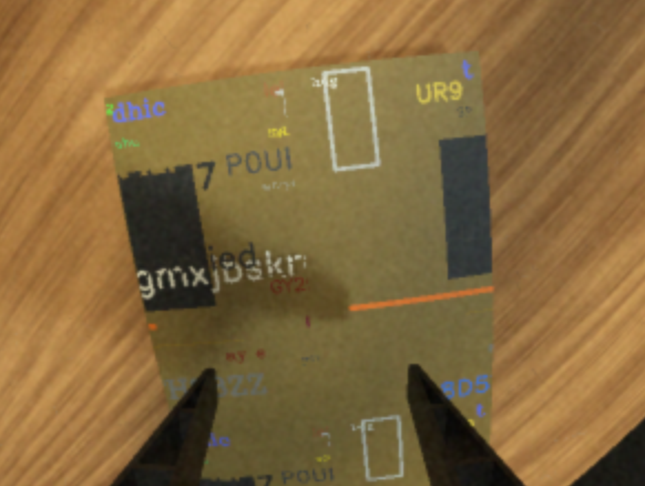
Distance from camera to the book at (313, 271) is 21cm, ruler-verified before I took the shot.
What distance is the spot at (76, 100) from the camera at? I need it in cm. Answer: Depth: 21.1cm.
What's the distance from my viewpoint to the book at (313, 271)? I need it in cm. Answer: The depth is 21cm.
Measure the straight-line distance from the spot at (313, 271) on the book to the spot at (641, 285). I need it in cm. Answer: It comes to 16.5cm.
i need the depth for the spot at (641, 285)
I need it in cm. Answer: That's 24.1cm.
